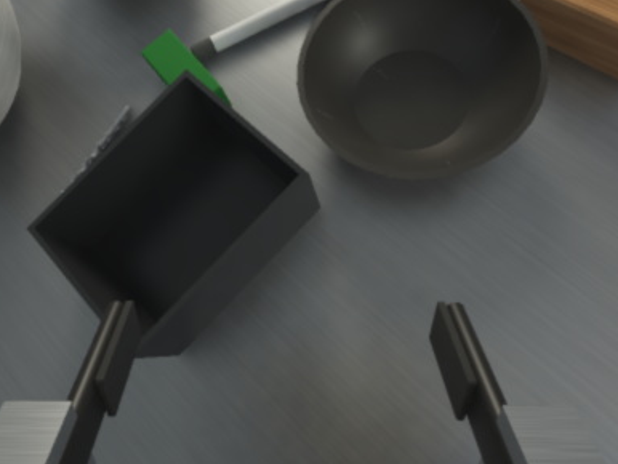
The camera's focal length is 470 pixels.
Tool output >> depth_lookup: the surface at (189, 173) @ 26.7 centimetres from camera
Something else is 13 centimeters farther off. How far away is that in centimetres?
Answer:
39.7
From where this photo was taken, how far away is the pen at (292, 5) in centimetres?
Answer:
27.8
